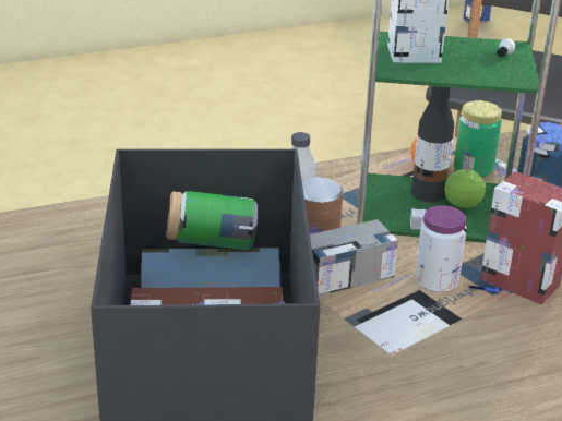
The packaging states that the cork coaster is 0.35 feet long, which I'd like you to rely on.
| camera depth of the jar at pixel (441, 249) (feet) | 5 |
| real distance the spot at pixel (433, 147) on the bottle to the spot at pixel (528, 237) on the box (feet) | 1 |
